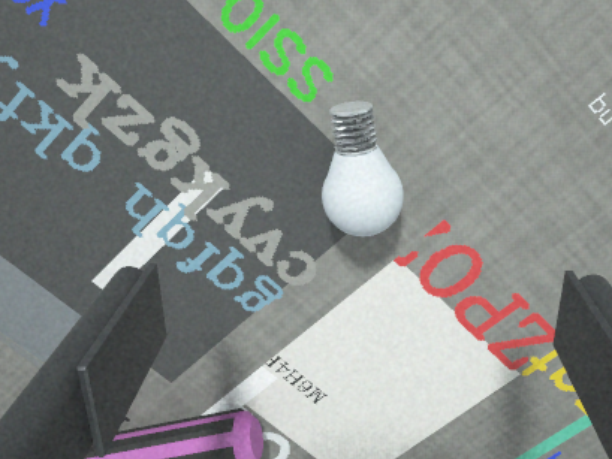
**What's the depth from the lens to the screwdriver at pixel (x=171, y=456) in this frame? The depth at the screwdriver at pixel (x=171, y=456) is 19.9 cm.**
19.9 cm

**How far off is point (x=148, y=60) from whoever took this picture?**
15.4 cm

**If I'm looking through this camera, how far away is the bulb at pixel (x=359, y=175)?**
14.4 cm

